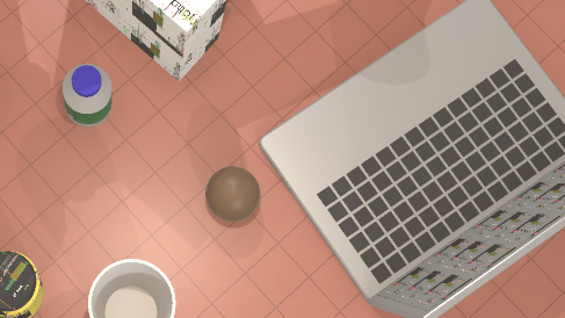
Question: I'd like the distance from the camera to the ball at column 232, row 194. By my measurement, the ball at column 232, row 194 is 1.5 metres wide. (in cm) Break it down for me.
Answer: 1.5 metres can't be right, so I'll go by the picture.
Actual size ≈ 5.4 cm
Endpoints: (205, 193), (259, 193)
Size in the image = 259 - 205 = 54 px
Focal length ≈ 1600 px
Distance from the camera = focal length · actual size / size in the image = 1600 · 5.4 / 54 = 160.0 cm
